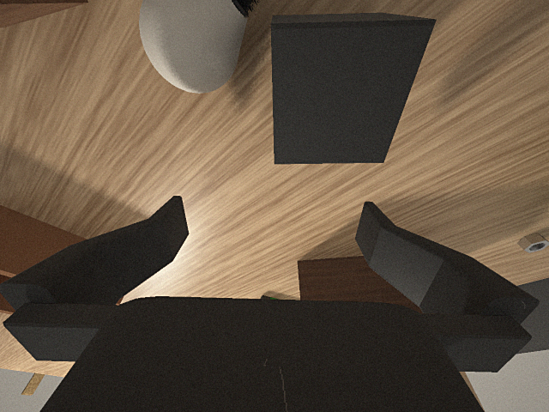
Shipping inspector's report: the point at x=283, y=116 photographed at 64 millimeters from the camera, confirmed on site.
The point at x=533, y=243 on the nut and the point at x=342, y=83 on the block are 197 millimeters apart.
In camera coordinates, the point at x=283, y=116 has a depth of 64 millimeters.
